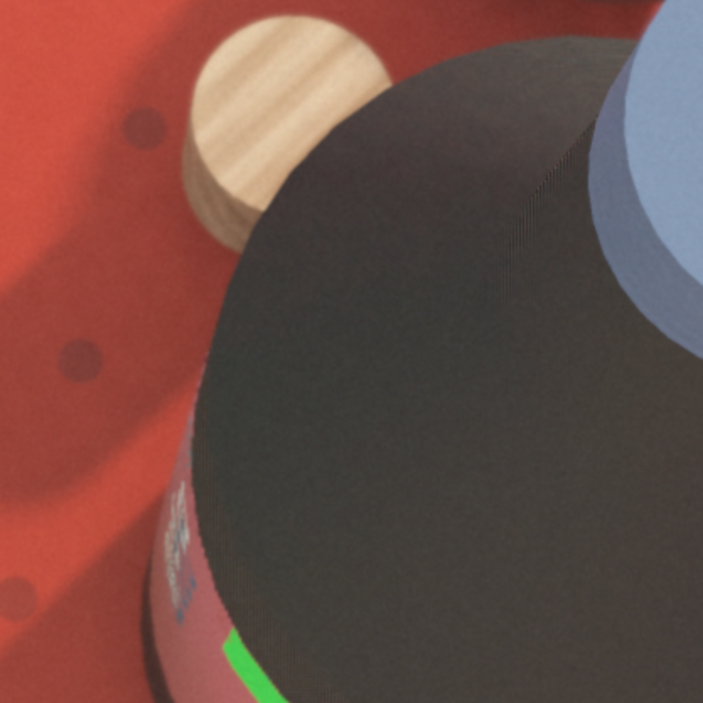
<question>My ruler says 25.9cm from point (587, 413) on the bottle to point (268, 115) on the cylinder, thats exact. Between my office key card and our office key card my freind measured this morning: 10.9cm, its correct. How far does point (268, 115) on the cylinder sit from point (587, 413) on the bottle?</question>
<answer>25.9cm, going by the figure you gave.</answer>
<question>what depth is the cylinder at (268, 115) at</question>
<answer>Depth: 61.3cm.</answer>
